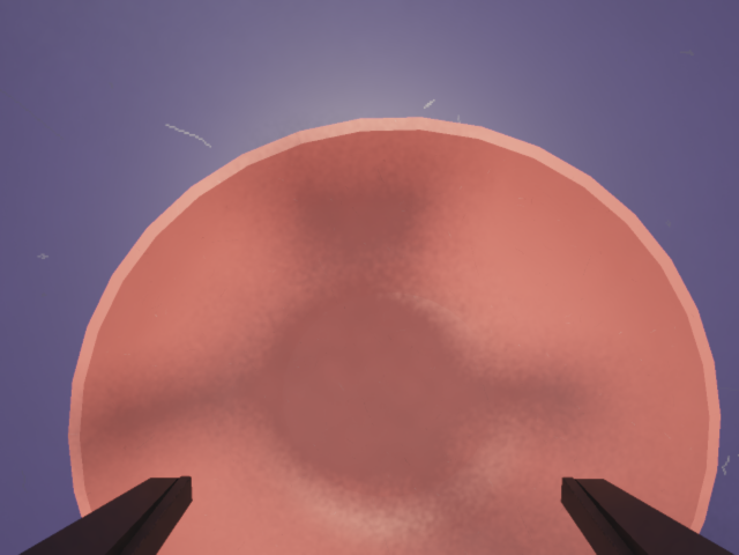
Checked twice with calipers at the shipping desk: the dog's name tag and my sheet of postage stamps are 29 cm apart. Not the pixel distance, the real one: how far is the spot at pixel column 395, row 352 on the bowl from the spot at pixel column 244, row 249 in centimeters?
It's about 6.3 cm.
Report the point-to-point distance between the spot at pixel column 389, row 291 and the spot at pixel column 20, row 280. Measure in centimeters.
Close to 13 cm.
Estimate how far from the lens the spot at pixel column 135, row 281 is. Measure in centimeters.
Maybe 12.2 cm.
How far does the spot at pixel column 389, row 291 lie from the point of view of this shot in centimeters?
The spot at pixel column 389, row 291 sits about 16.1 cm away.
